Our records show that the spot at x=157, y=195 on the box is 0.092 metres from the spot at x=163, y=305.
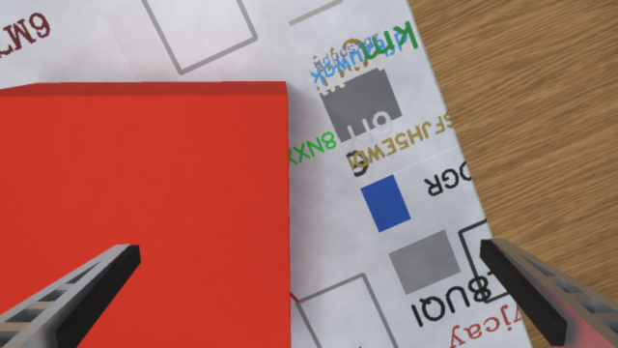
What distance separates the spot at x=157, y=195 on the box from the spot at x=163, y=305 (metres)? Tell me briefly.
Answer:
I'll go with the given 0.092 metres.
